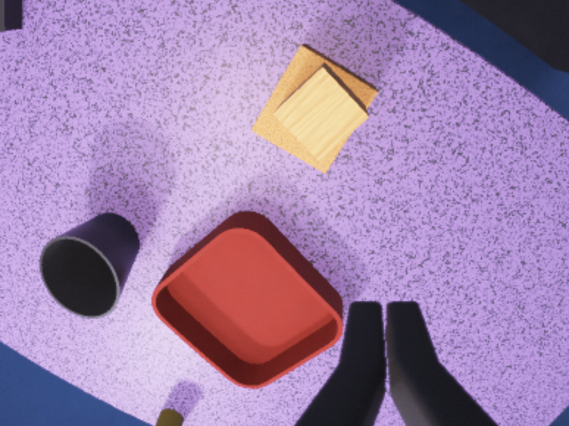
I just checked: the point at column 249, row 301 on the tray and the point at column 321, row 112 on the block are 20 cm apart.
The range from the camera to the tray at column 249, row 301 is 40 cm.
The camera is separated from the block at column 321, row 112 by 27 cm.
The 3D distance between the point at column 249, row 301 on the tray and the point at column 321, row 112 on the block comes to 20 cm.
